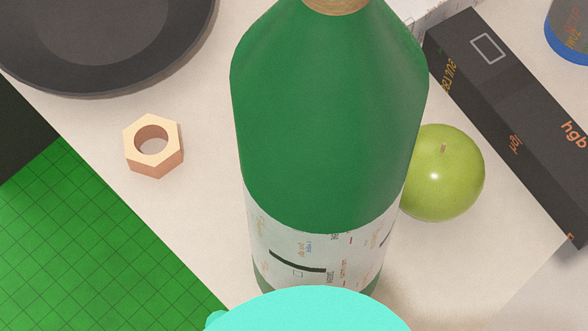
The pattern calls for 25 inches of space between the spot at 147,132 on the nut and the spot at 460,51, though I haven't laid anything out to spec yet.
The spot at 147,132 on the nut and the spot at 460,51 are 9.2 inches apart.
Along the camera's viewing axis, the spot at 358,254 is 17.9 inches out.
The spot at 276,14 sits 13.1 inches from the camera.
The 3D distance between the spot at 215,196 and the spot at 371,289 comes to 5.2 inches.
